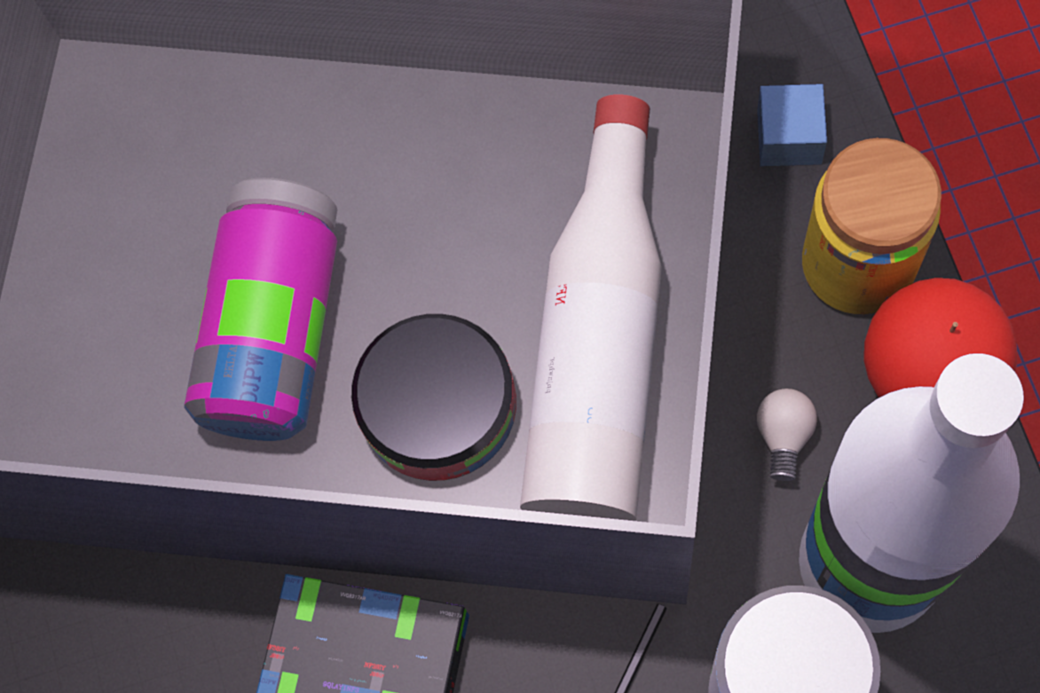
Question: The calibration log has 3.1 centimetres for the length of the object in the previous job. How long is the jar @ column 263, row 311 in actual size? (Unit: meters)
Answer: 0.137 m.

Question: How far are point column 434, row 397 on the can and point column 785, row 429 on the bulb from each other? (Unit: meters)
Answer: 0.184 m.

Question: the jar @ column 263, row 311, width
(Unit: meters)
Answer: 0.062 m.

